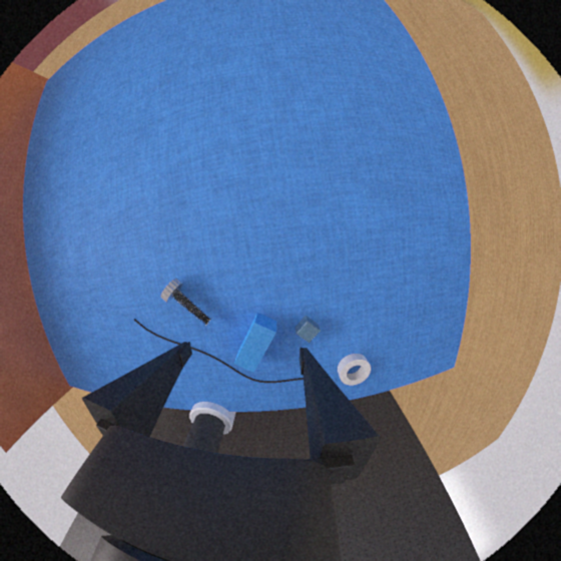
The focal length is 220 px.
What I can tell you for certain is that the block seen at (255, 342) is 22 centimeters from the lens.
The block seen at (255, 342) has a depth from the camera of 22 centimeters.
